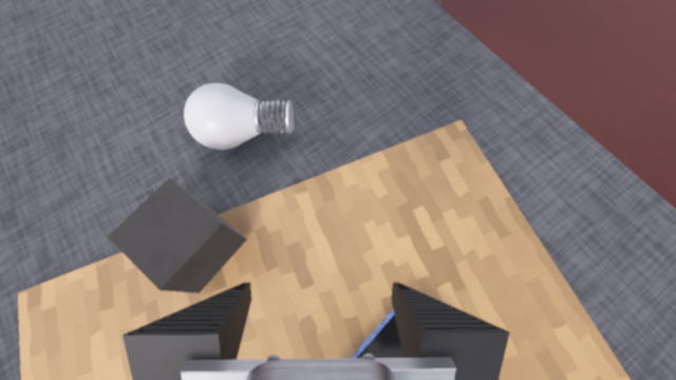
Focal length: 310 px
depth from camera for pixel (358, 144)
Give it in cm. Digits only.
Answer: 26.5
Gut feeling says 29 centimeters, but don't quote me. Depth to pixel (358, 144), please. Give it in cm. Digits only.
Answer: 26.5
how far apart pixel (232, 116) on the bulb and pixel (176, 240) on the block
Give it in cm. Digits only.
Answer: 9.6
